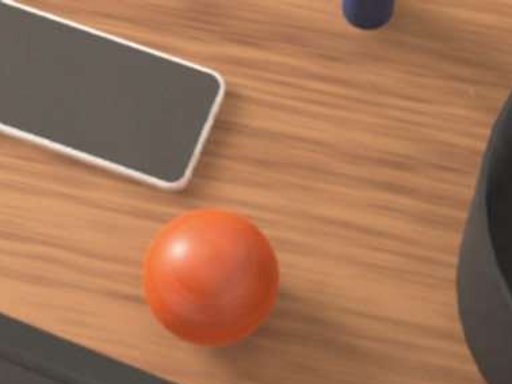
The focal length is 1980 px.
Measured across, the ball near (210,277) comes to 6.6 cm.
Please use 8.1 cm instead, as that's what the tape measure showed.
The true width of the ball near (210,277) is 8.1 cm.
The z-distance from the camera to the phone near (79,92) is 126.2 cm.
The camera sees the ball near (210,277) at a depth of 114.9 cm.
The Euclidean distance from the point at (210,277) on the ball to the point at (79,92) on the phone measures 18.5 cm.
